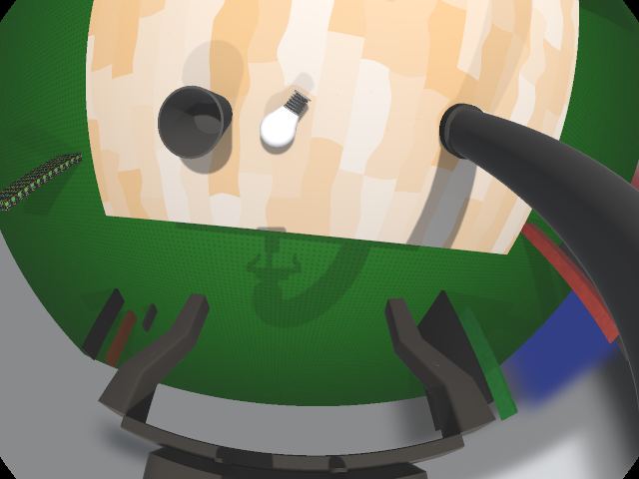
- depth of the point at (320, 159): 338 millimeters
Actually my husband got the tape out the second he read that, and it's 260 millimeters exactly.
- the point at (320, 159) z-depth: 260 millimeters
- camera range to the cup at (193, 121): 217 millimeters
